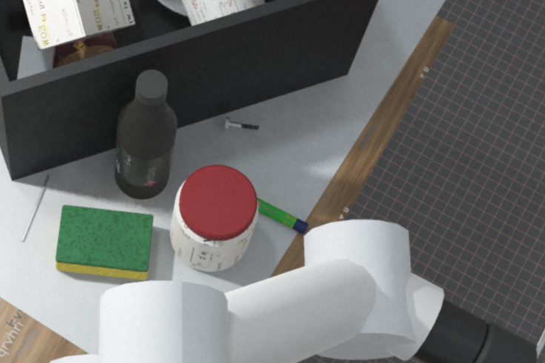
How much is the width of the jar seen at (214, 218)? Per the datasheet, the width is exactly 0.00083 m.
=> I think there's been a mix-up: it looks like 0.08 m, not 0.00083 m.
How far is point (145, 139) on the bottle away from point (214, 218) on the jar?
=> about 0.11 m
